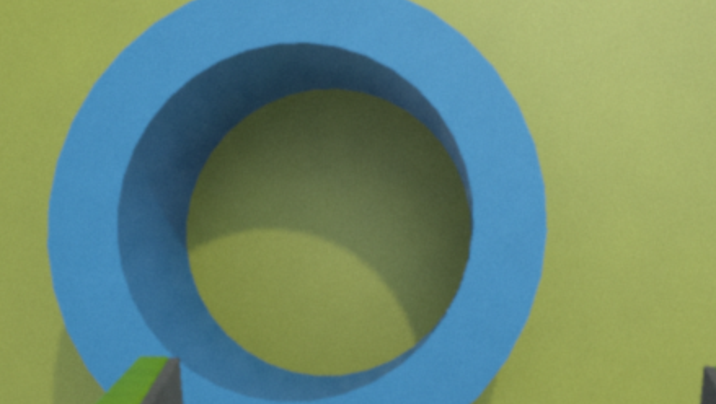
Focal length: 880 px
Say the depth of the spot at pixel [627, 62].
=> approximately 22.9 cm
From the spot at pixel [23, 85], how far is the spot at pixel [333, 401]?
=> approximately 13.1 cm
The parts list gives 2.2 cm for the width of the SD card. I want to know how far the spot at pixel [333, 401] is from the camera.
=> approximately 18.3 cm
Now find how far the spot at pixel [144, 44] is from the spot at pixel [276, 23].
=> approximately 2.9 cm
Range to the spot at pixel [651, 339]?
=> approximately 22.3 cm
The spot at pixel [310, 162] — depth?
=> approximately 23.7 cm
